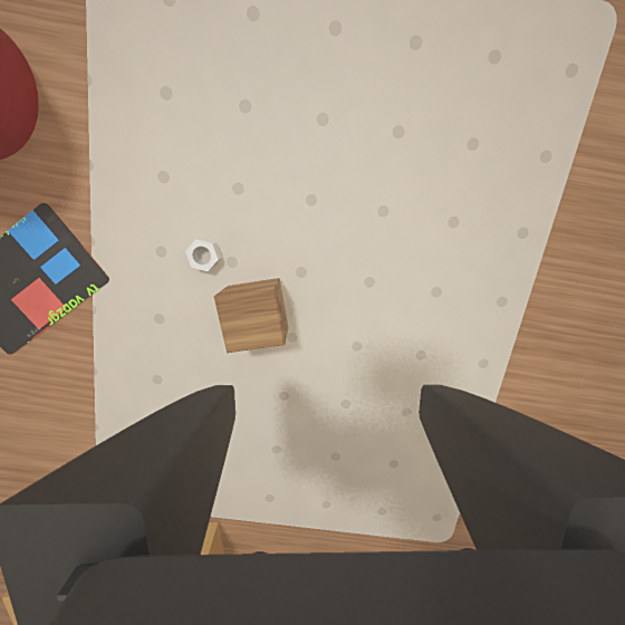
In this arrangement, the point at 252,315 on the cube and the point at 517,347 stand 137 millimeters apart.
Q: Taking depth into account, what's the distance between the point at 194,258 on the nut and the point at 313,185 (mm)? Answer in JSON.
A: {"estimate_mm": 64}
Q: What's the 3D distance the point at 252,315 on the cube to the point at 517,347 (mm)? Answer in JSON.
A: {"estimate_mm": 137}
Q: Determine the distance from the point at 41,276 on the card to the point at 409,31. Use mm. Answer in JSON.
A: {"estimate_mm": 199}
